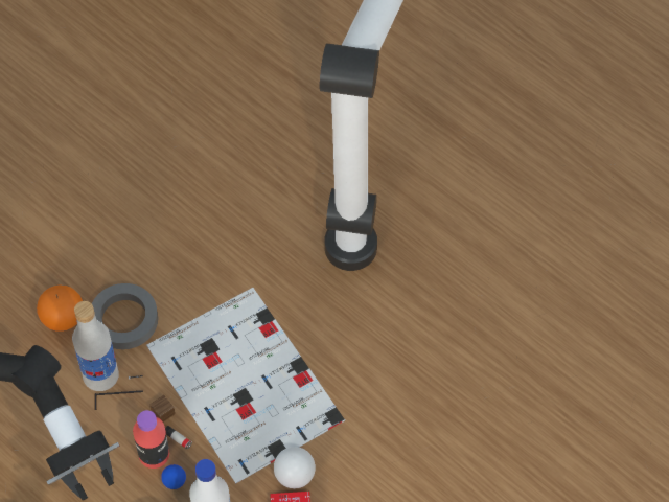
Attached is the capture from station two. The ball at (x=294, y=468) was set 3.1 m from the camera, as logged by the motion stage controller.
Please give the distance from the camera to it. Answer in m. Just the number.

3.1

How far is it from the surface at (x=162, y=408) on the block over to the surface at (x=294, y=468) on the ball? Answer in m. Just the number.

0.28

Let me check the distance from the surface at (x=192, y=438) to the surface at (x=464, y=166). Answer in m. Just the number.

0.8

